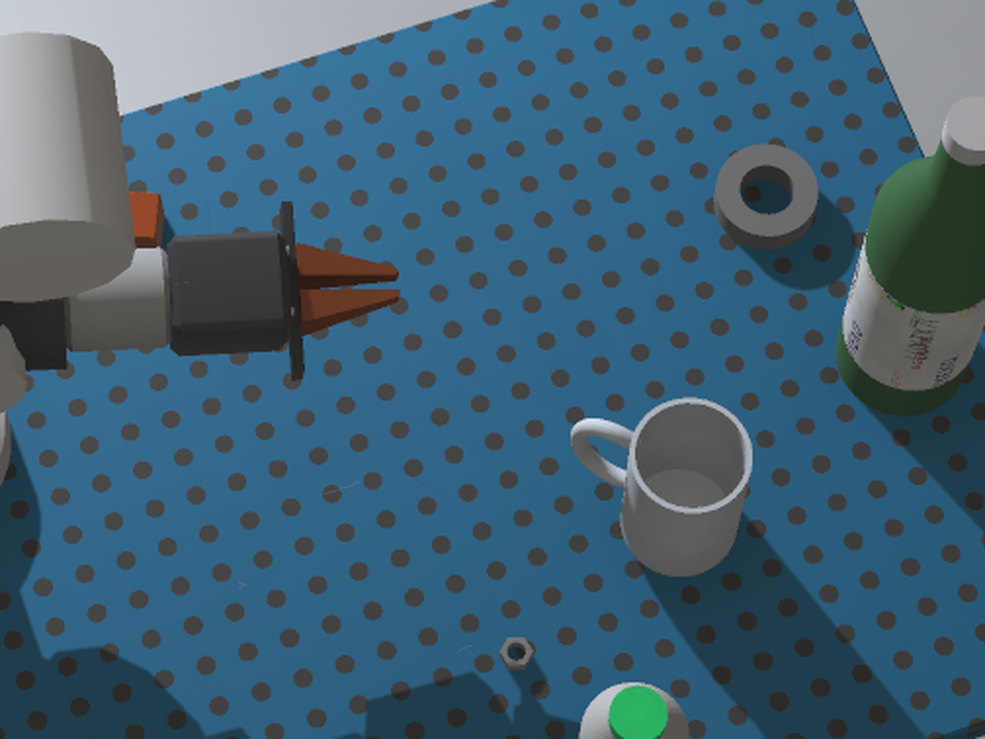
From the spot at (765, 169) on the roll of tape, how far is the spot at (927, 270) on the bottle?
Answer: 0.8 ft.
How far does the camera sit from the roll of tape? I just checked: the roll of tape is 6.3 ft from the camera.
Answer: 6.3 ft.
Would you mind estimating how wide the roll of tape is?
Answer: 0.2 ft.
